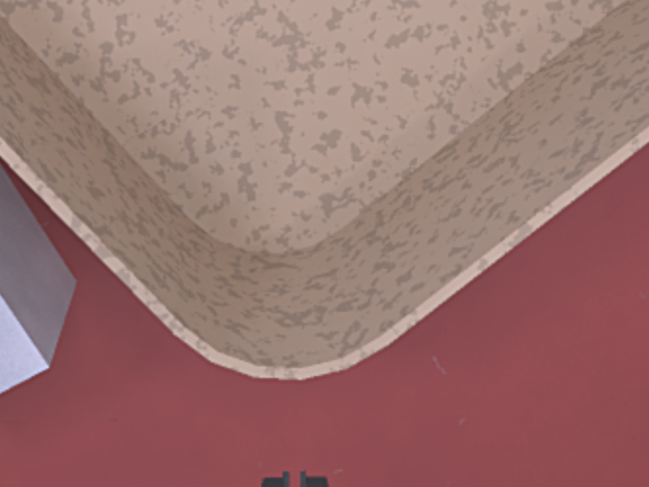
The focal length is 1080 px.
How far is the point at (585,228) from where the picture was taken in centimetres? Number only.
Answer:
35
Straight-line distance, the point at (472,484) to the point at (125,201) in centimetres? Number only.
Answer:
16.8
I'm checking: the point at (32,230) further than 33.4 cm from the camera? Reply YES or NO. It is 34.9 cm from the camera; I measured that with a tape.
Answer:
YES
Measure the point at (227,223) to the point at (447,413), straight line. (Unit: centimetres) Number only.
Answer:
11
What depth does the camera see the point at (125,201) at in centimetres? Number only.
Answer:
31
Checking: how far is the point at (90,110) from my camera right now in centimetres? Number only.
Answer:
34.5
